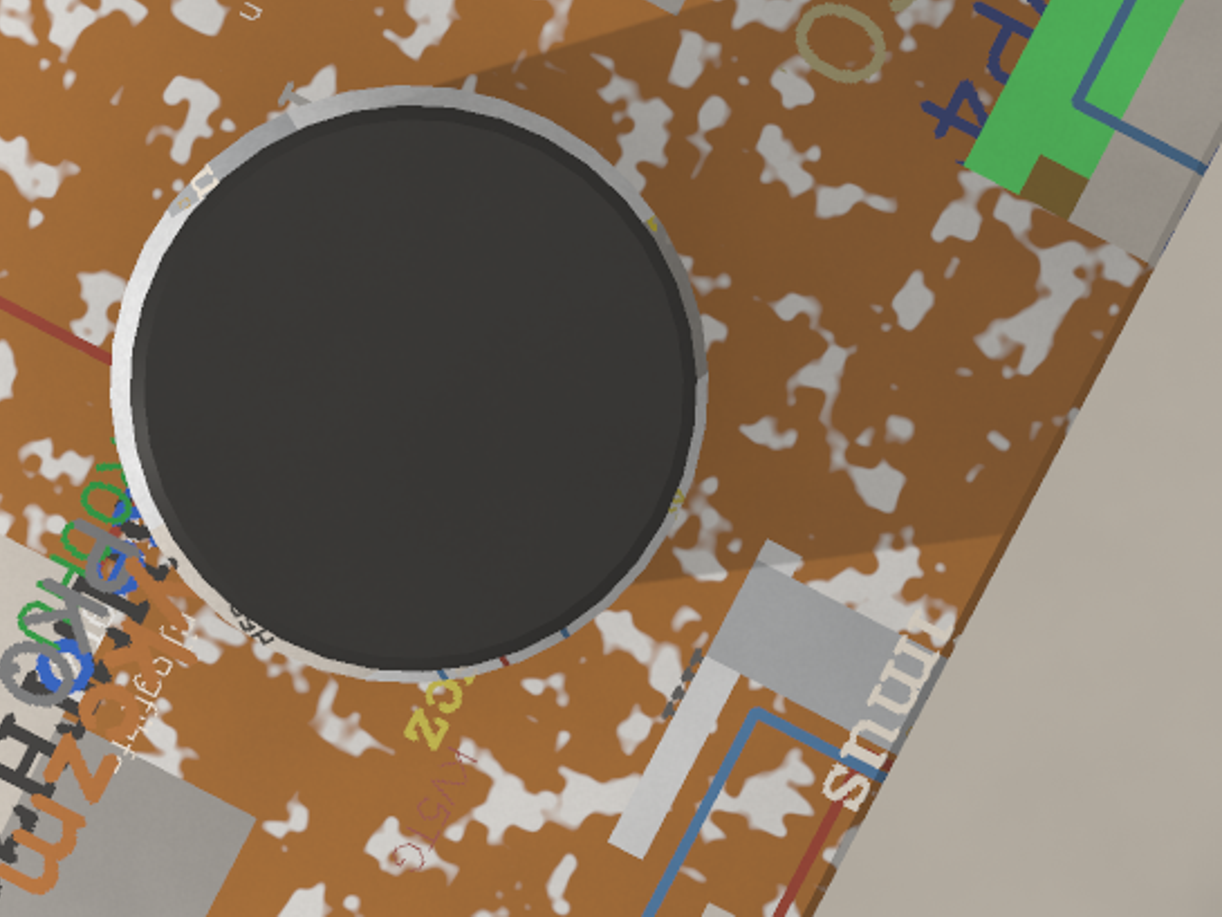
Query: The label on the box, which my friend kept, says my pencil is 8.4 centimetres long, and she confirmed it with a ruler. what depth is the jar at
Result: ~58.1 centimetres
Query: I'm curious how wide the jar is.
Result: ~8.2 centimetres
